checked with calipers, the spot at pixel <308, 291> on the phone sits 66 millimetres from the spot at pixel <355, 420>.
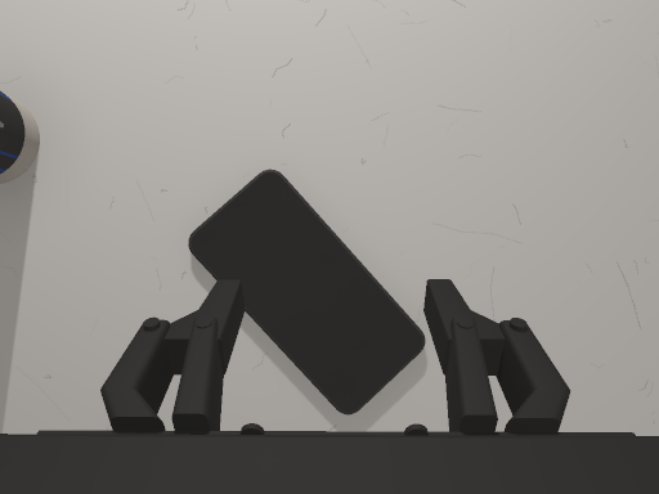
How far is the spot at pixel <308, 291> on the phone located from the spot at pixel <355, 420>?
66 millimetres
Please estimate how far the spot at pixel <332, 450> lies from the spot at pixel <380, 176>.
Approx. 159 millimetres
